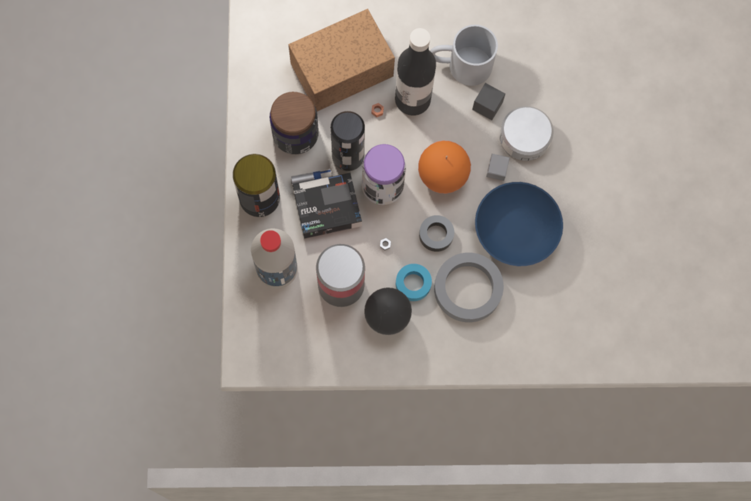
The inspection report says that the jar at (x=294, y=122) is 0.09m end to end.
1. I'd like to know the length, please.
0.09m.
